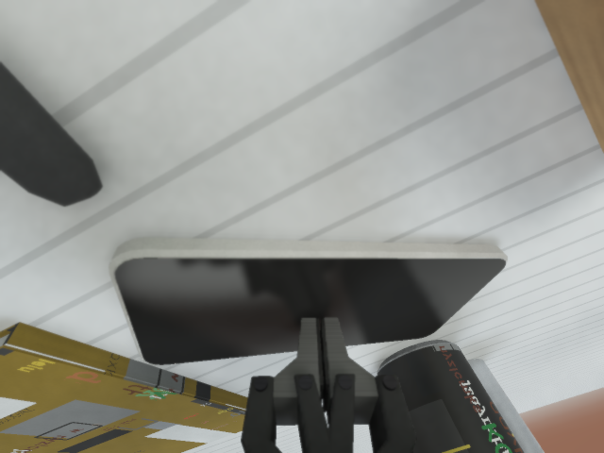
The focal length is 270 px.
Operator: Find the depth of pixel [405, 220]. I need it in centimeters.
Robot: 10.1
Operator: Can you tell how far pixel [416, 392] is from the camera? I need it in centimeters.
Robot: 17.3
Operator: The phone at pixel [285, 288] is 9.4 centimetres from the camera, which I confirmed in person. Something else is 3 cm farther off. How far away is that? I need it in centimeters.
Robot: 12.4
